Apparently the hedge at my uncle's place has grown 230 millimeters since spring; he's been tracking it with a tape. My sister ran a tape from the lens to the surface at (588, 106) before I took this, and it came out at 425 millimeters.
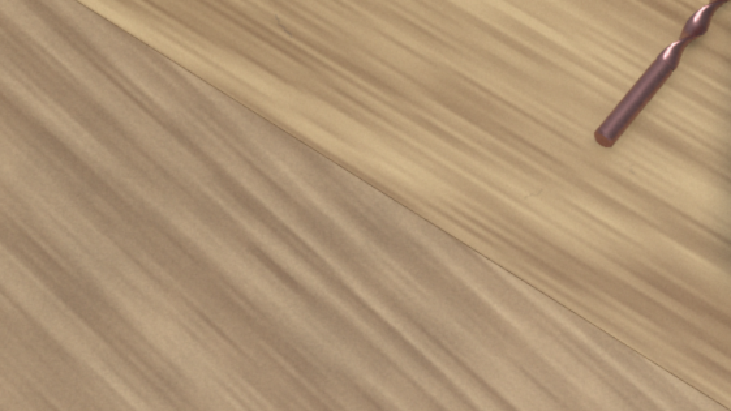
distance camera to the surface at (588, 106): 425 millimeters
